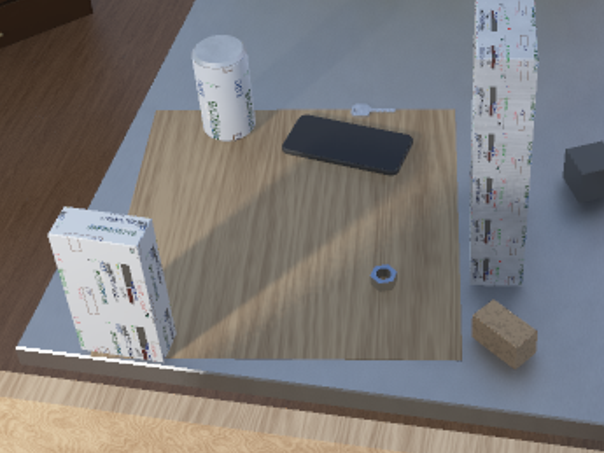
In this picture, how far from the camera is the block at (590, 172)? 1.352 meters.
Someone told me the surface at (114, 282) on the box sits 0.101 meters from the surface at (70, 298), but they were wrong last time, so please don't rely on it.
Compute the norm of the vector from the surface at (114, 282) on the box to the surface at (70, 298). 0.063 meters.
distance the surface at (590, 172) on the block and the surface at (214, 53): 0.464 meters.
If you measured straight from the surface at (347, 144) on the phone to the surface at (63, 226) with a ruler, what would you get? 0.429 meters.
